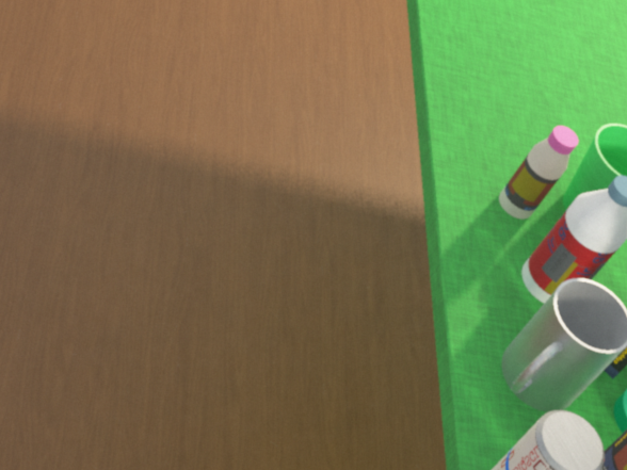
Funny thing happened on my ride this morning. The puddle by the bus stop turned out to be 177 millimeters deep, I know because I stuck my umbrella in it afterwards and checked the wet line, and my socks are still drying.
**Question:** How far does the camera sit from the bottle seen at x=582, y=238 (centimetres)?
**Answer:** about 120.8 centimeters

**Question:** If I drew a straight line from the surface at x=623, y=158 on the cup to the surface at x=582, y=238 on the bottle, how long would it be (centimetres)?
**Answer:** about 21.5 centimeters

